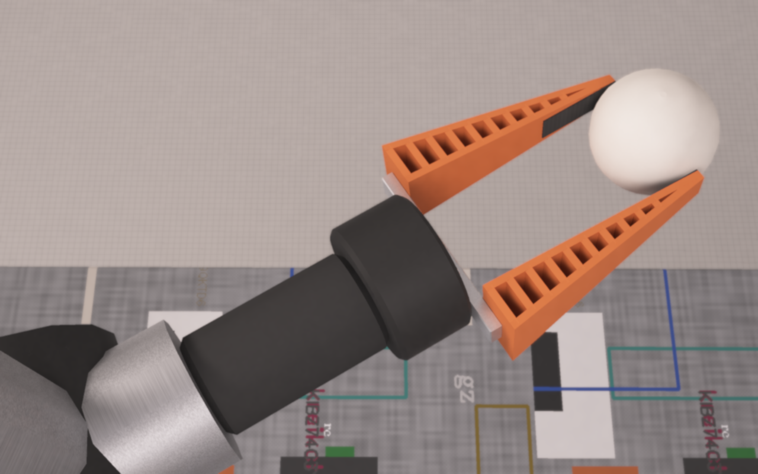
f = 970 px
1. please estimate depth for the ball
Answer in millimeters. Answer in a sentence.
The ball sits 410 millimeters from the camera.
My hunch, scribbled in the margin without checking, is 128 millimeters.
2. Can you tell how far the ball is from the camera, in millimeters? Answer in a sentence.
The camera is separated from the ball by 410 millimeters.
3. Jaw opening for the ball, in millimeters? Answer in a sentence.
The width of the ball is 55 millimeters.
